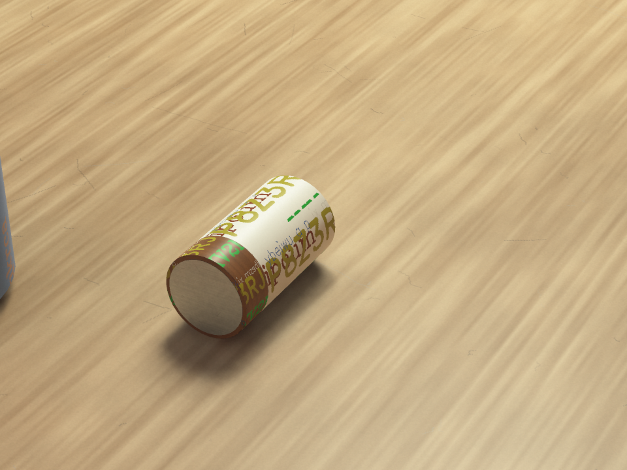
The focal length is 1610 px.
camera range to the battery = 21.6 inches
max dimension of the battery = 2.7 inches
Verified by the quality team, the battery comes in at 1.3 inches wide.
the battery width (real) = 1.3 inches
